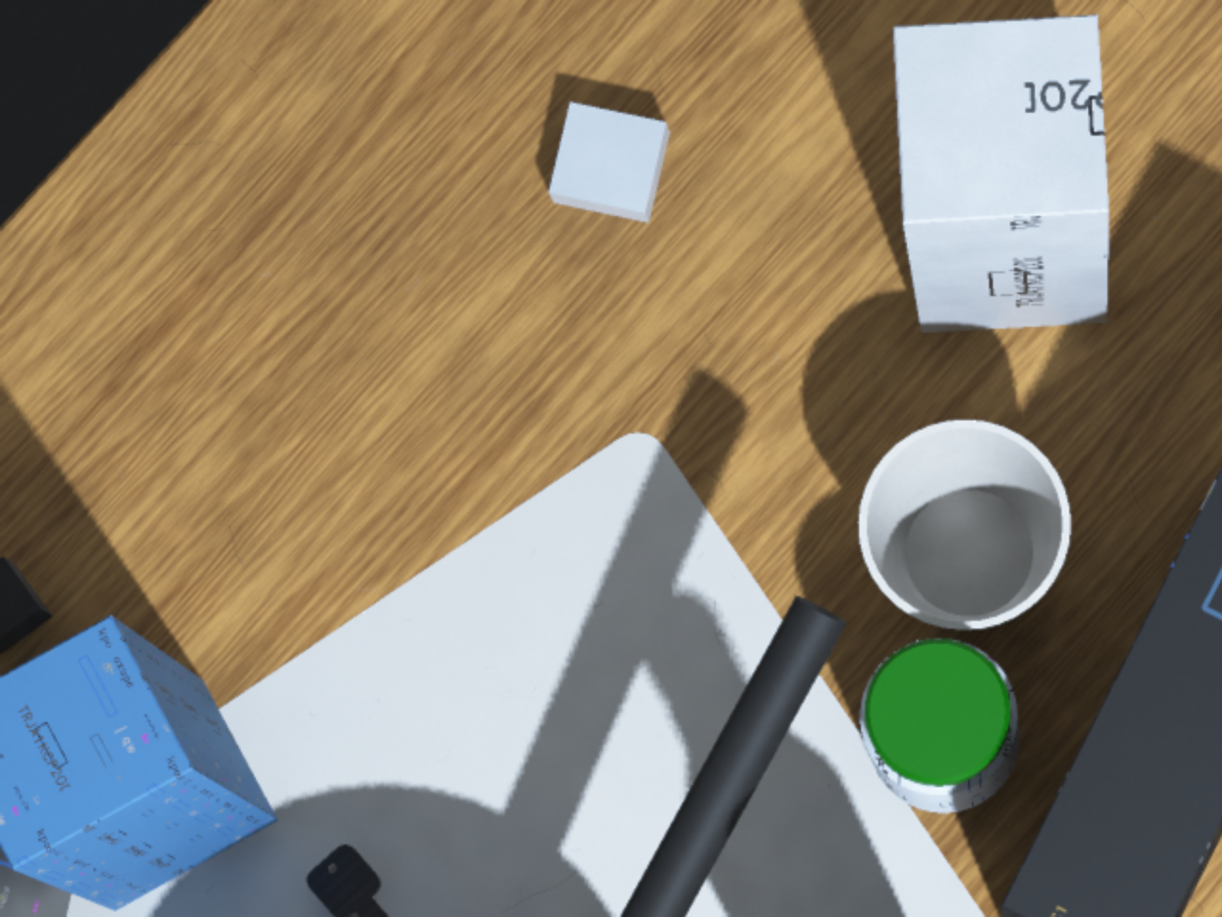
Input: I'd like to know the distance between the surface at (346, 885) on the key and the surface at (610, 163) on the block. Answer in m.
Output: around 0.31 m
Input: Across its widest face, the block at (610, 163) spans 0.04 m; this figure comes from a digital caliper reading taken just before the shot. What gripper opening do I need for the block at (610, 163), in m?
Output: 0.04 m
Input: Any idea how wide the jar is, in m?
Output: around 0.06 m
